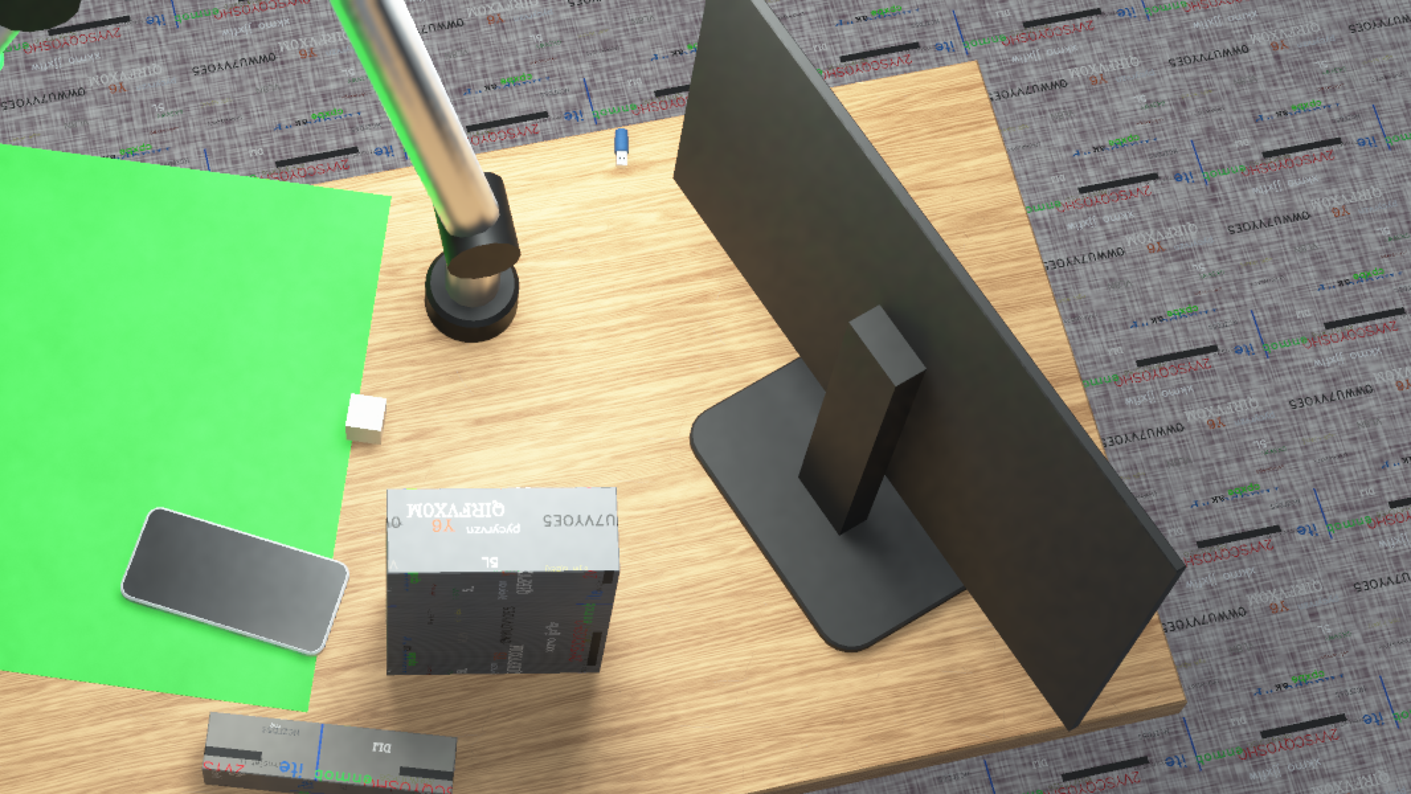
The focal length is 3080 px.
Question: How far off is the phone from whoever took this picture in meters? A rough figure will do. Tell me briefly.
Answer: Maybe 2.3 m.

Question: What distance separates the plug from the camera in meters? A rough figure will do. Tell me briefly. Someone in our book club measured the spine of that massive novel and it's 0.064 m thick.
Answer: 2.4 m from the camera.

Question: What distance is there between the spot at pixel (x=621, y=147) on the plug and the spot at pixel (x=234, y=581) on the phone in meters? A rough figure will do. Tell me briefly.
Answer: roughly 0.5 m

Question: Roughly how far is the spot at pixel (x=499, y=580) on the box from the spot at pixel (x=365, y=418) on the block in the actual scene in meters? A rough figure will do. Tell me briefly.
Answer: About 0.3 m, straight-line.

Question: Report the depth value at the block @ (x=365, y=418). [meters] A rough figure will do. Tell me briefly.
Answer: Roughly 2.3 m.

